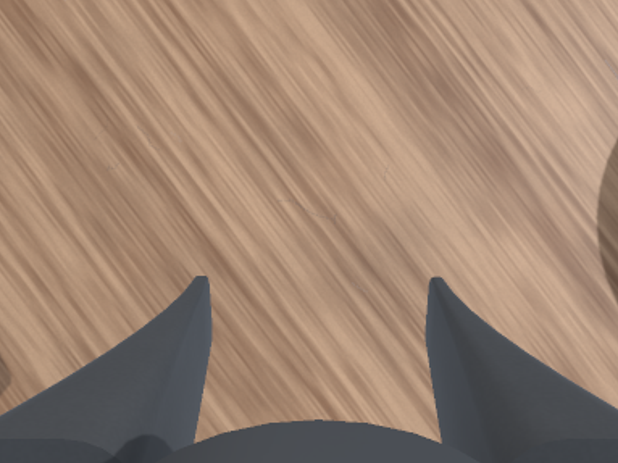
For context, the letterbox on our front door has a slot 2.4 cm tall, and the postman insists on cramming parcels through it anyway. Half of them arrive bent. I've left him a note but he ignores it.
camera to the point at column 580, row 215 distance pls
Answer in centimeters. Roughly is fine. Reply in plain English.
I'd estimate 25 cm.

